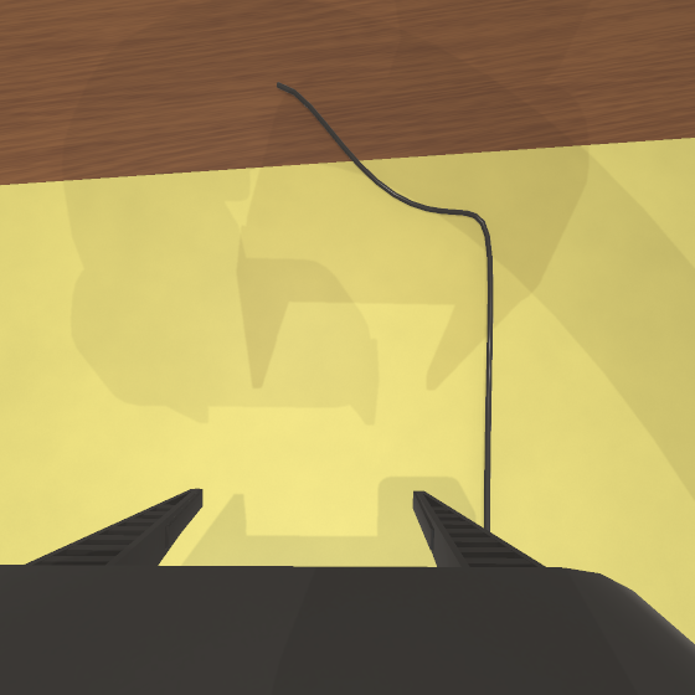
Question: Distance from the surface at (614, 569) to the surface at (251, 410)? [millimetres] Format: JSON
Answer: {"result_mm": 211}

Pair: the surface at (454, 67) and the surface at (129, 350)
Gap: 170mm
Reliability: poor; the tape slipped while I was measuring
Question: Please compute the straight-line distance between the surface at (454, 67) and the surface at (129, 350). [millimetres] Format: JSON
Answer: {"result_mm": 276}

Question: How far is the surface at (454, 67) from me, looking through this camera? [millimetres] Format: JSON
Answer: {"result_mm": 219}

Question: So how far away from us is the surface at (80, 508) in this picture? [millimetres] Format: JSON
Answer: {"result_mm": 168}

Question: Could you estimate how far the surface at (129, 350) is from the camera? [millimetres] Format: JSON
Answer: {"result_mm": 181}

